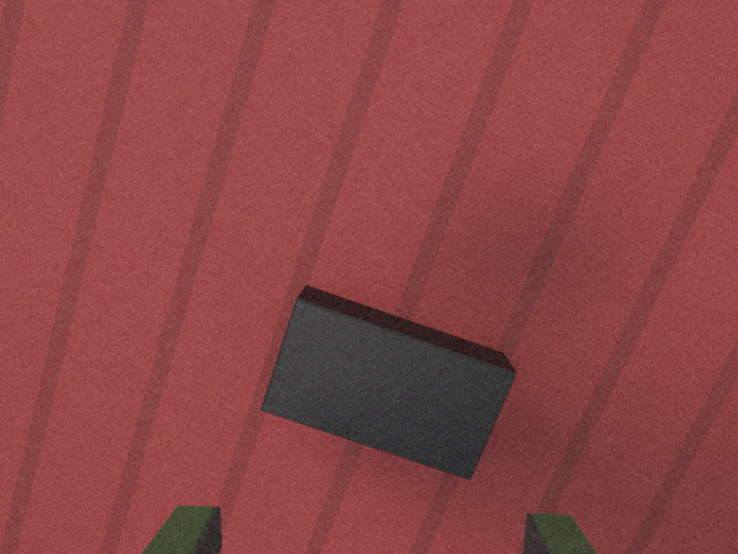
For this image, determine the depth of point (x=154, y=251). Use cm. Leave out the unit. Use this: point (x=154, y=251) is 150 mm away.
15
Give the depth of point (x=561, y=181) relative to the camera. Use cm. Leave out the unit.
14.2
